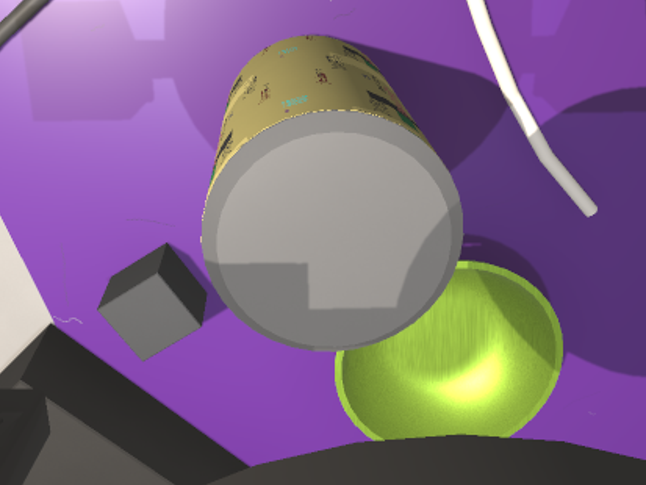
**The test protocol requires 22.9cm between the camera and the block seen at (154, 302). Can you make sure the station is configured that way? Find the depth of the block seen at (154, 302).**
approx. 29cm

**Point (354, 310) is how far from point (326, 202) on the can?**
approx. 3.1cm

